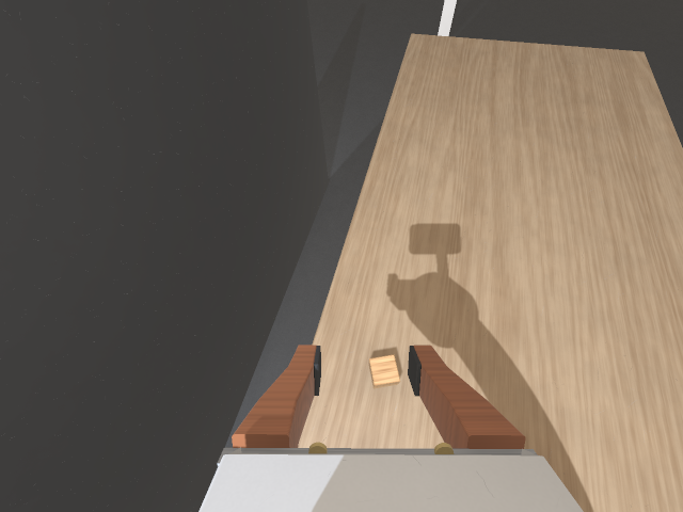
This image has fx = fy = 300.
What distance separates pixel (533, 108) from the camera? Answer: 73.7 cm
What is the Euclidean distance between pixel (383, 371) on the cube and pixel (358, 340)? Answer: 7.2 cm
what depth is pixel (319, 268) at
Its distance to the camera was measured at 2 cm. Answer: 2 cm can't be right. It looks like about 139.5 cm.
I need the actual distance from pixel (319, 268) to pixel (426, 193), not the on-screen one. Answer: 84.4 cm
